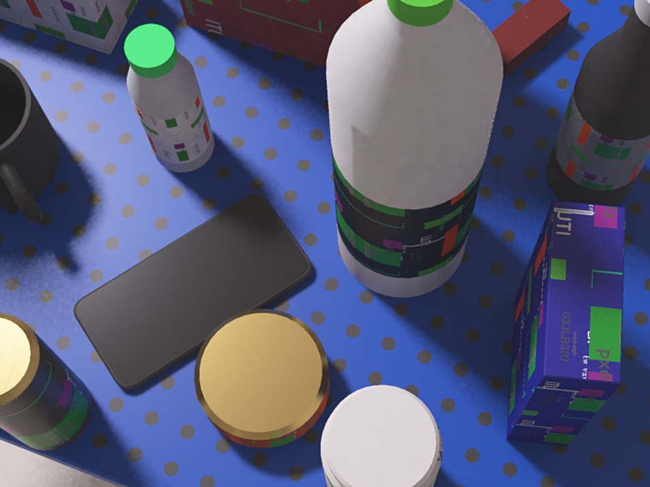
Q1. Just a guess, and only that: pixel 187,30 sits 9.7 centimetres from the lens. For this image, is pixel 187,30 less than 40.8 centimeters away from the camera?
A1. No.

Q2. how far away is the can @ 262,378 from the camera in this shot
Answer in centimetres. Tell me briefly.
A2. The z-distance from the camera to the can @ 262,378 is 71.2 centimeters.

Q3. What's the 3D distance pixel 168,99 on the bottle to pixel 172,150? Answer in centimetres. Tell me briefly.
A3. Measured point to point, pixel 168,99 on the bottle and pixel 172,150 are 6.6 centimeters apart.

